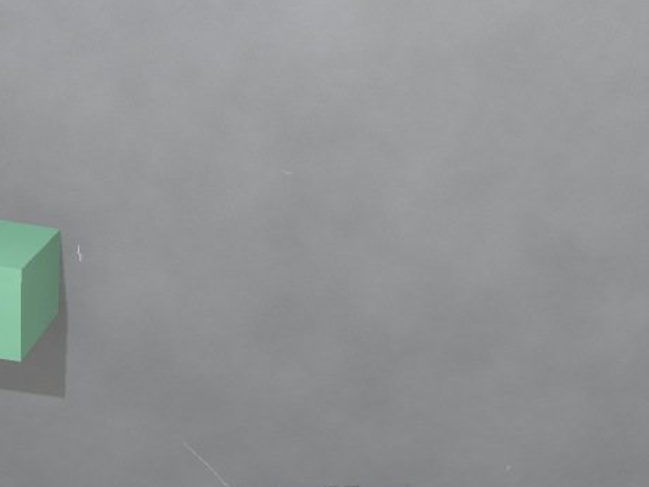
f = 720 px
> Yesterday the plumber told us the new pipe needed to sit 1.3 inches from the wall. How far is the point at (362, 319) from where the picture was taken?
15 inches
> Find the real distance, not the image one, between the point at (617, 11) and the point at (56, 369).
13.2 inches
